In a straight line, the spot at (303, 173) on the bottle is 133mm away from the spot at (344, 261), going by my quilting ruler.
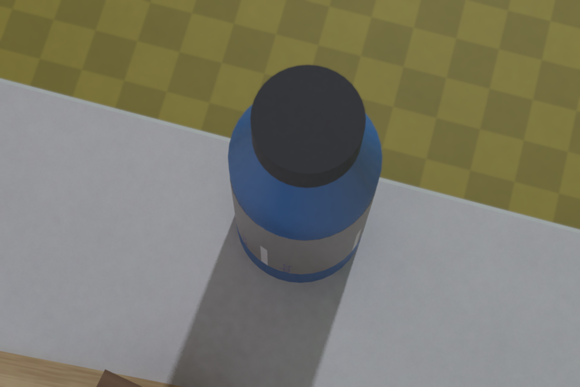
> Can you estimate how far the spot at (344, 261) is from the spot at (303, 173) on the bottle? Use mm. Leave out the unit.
133
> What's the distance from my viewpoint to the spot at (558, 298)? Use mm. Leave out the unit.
522
